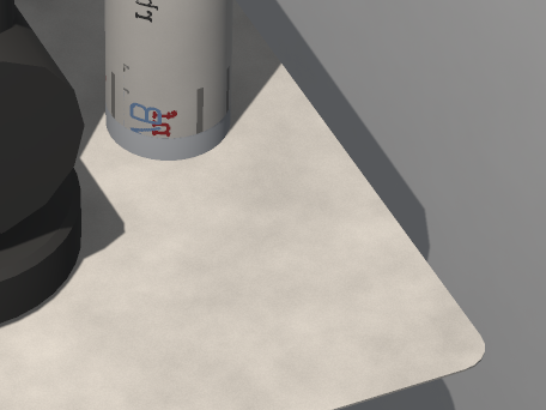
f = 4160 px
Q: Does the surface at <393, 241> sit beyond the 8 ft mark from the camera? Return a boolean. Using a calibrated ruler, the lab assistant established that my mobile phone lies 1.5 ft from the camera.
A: false
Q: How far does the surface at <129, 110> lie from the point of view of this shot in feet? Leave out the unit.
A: 7
